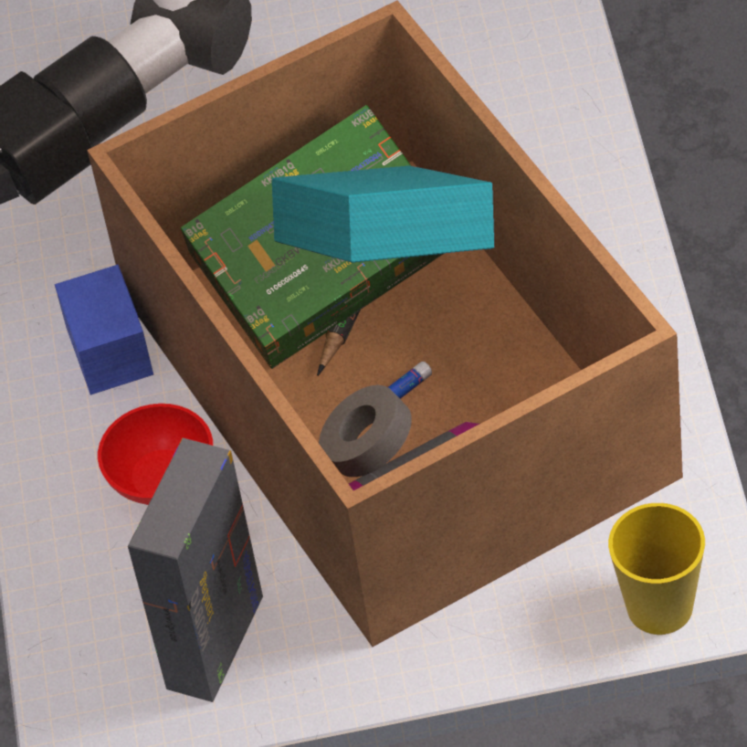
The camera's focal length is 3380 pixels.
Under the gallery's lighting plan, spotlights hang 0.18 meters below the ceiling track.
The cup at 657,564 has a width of 0.06 meters.
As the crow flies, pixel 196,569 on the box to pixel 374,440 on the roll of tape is 0.18 meters.
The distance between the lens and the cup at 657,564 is 2.38 meters.
